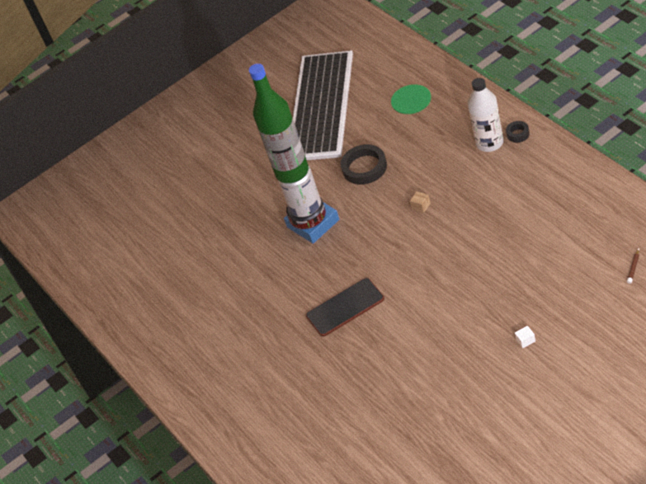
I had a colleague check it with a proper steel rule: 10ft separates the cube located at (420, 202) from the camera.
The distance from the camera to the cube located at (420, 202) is 10ft.
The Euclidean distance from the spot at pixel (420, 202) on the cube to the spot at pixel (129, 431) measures 4.3ft.
